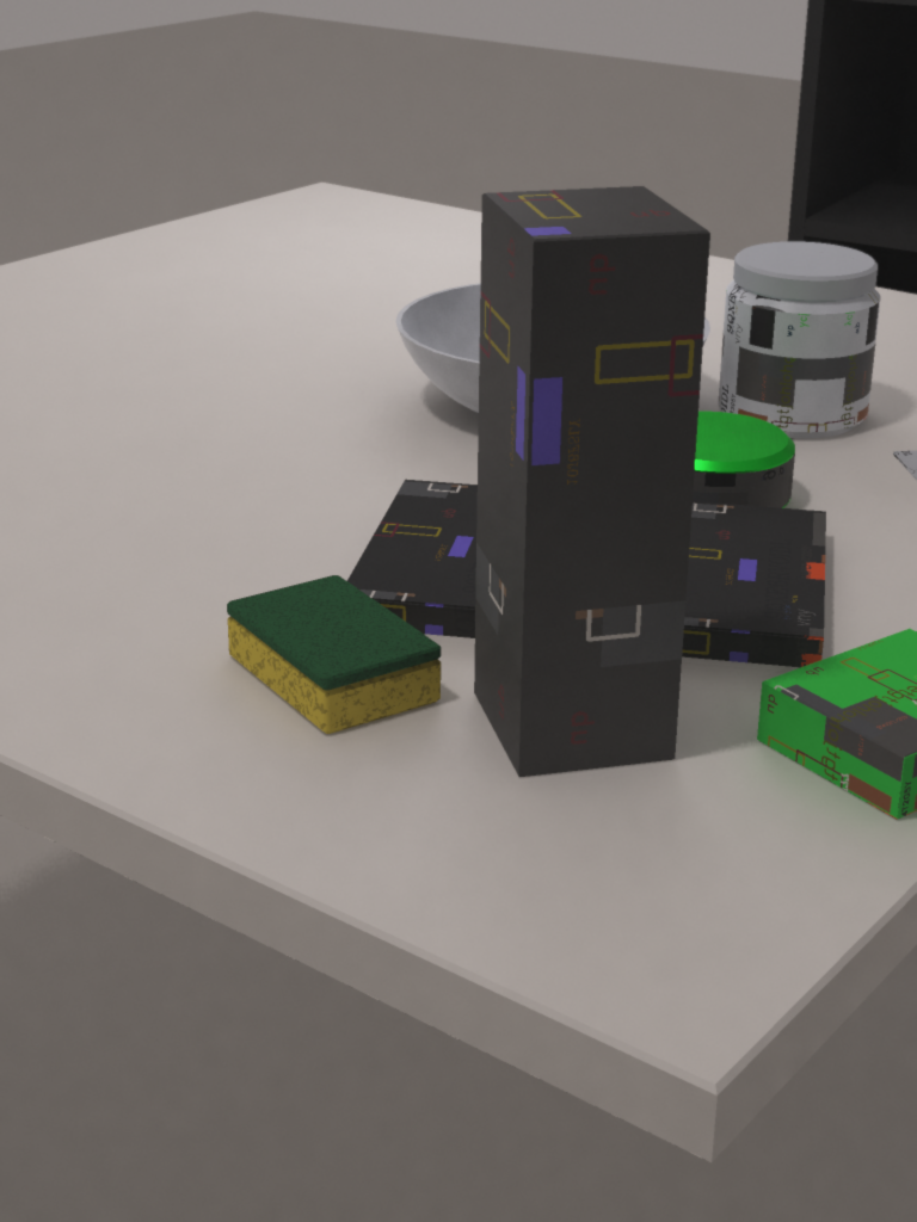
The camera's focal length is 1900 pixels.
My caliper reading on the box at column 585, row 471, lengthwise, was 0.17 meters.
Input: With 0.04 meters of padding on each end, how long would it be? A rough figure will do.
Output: 0.25 meters
